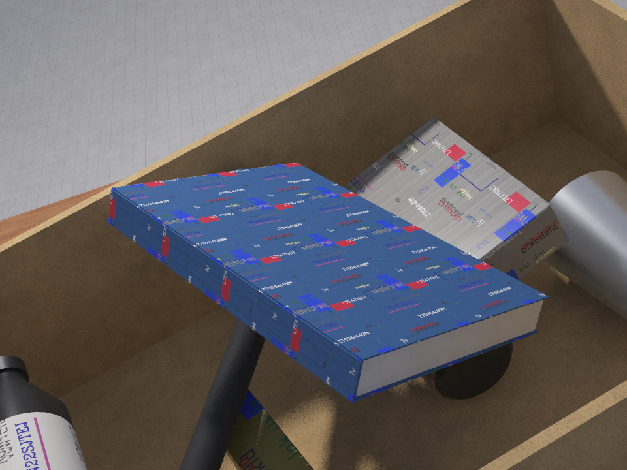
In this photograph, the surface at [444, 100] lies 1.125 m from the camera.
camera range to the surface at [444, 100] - 1.125 m
